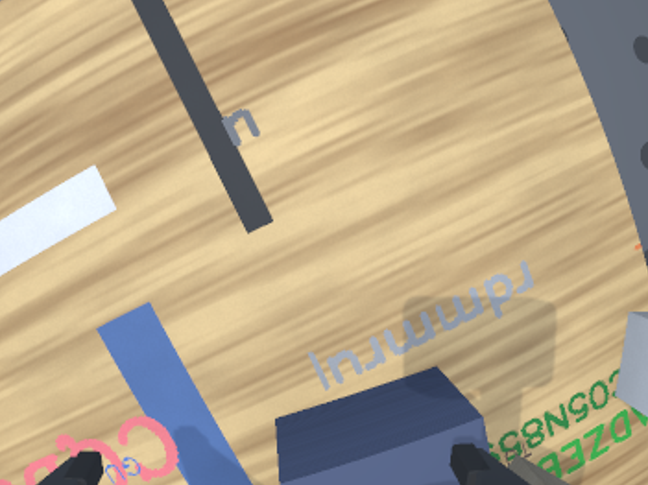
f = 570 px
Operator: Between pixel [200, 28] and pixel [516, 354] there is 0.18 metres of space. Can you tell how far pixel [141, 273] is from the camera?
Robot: Depth: 0.207 metres.
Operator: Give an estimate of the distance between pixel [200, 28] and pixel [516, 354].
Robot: From what you told me, 0.18 metres.
